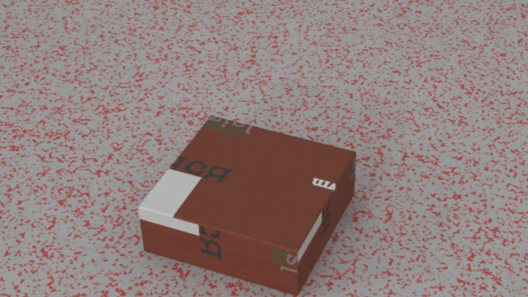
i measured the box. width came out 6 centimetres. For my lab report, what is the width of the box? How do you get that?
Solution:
Real span ≈ 6.0 cm, as given
There's nothing to calculate: the width is 6.0 cm.
